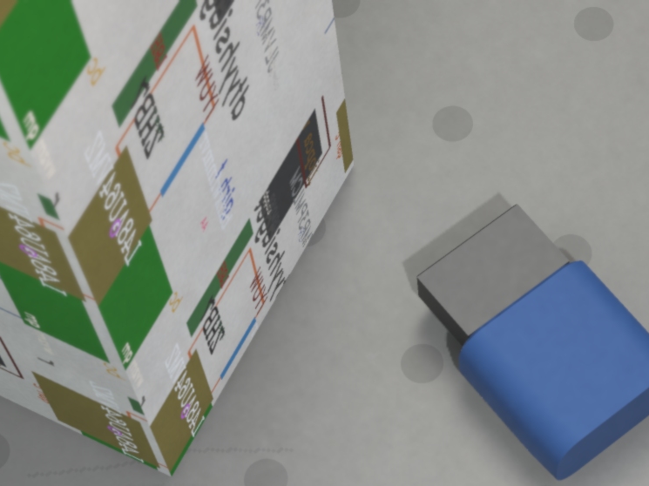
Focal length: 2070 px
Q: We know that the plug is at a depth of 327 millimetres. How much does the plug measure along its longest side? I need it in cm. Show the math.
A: Depth ~ 32.7 cm (from the question)
Edge pixels: (461, 244), (624, 433)
Apparent span = sqrt((624 - 461)**2 + (433 - 244)**2) = 250 px
Physical span = depth * apparent span / focal length = 32.7 * 250 / 2070 = 3.9 cm
